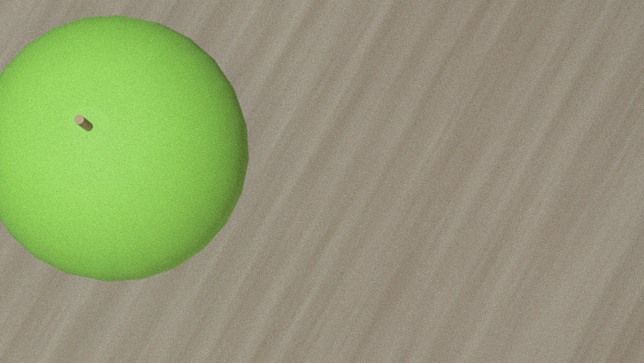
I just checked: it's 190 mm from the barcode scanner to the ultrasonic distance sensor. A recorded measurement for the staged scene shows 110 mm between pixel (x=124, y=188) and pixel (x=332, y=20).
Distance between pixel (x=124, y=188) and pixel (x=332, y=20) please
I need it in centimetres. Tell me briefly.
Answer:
I get 11 cm.
